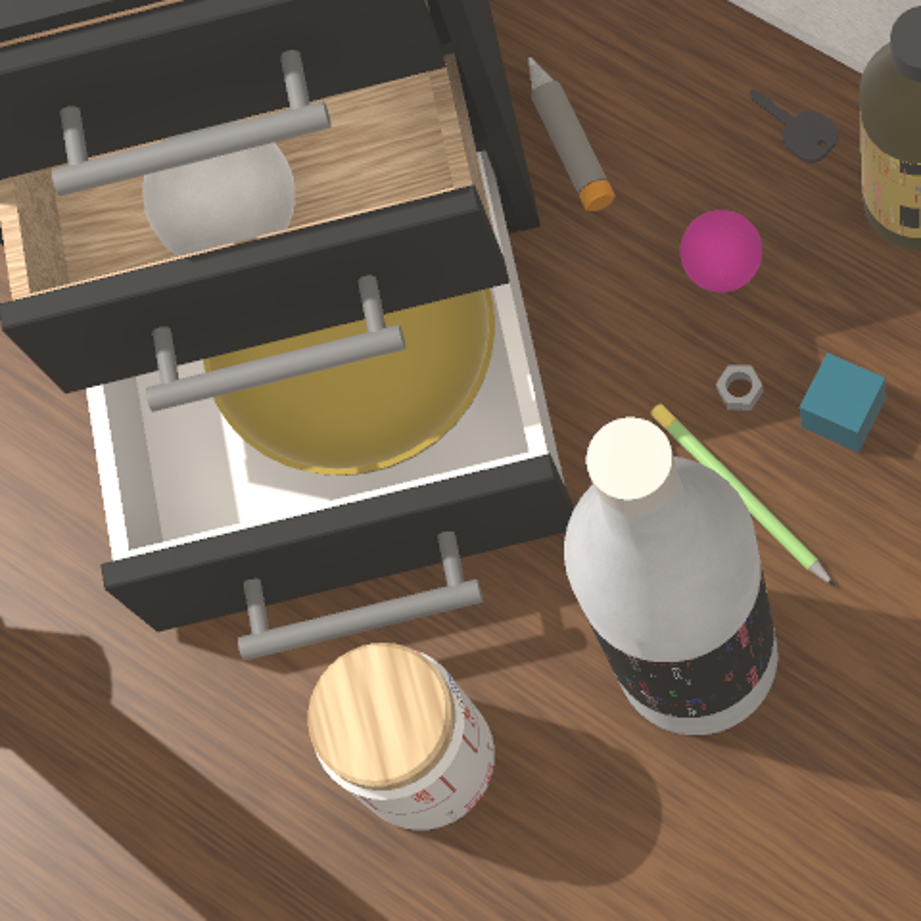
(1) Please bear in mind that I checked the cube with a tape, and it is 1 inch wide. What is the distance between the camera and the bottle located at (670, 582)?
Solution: 27.1 inches
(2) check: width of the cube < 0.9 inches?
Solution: No
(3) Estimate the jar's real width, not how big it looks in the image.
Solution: 2 inches
